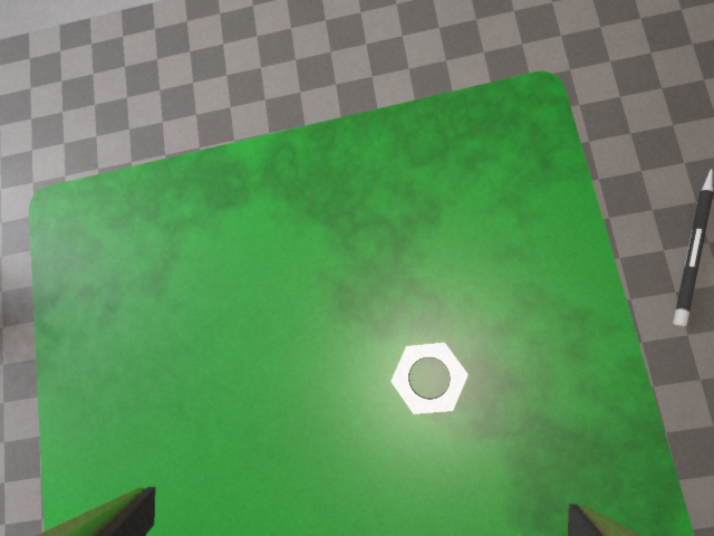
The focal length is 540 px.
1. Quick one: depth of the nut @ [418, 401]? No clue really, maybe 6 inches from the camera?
Approximately 12.1 inches
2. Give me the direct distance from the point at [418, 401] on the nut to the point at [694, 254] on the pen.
Approximately 7.3 inches
